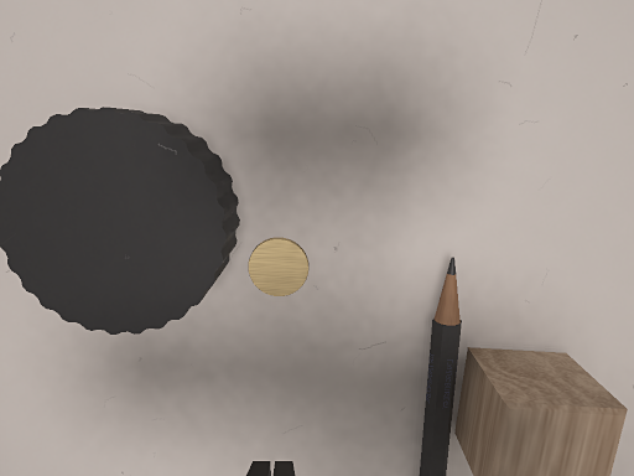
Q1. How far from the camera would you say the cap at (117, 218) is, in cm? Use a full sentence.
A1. The range from the camera to the cap at (117, 218) is 11.7 cm.

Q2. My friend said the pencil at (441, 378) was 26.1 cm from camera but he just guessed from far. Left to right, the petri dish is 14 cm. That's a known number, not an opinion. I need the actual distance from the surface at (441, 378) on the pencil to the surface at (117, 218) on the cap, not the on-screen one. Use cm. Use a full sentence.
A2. The Euclidean distance from the surface at (441, 378) on the pencil to the surface at (117, 218) on the cap measures 10.7 cm.

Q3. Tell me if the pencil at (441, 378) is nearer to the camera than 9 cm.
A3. nope

